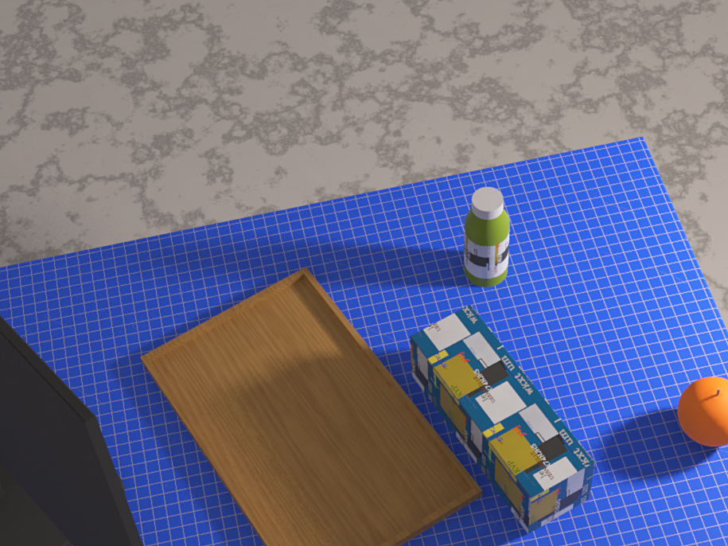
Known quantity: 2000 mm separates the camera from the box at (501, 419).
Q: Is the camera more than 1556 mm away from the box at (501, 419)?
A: Yes
